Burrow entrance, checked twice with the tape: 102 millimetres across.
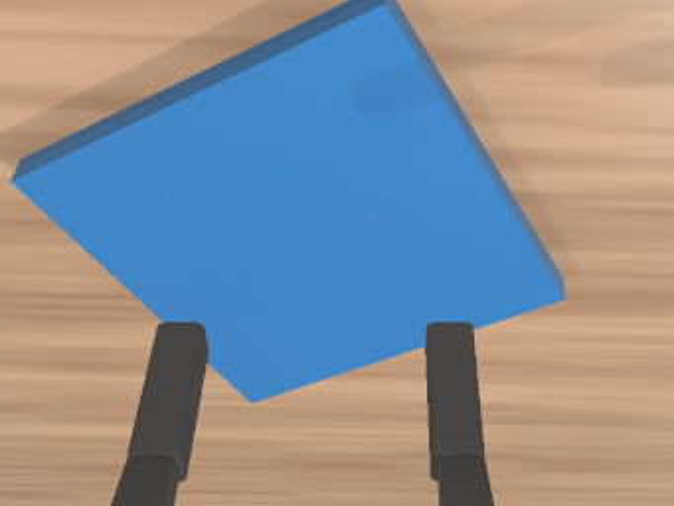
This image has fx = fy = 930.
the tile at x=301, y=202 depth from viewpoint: 181 millimetres
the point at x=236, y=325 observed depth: 208 millimetres
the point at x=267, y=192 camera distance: 179 millimetres
